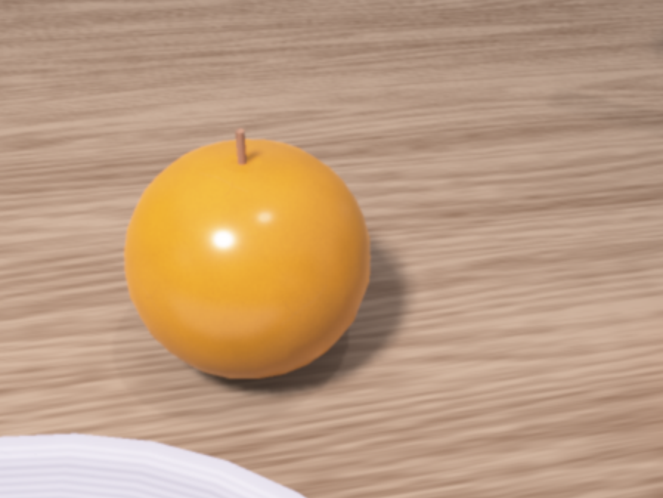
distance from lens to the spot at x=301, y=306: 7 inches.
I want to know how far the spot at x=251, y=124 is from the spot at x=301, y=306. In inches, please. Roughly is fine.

6

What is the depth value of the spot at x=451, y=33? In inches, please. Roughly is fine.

15

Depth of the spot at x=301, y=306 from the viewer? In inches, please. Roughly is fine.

7

